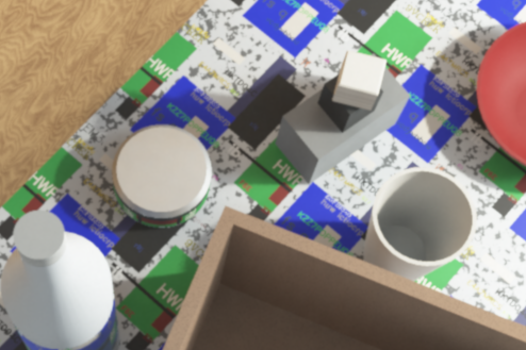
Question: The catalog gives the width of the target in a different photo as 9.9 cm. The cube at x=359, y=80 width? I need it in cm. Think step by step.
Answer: Depth ≈ 85.3 cm
Opposite edges: (338, 75), (380, 85)
Size in the image = √((380 − 338)² + (85 − 75)²) = 43 px
Focal length ≈ 1100 px
Actual size = depth × size in the image ÷ focal length = 85.3 × 43 ÷ 1100 = 3.3 cm
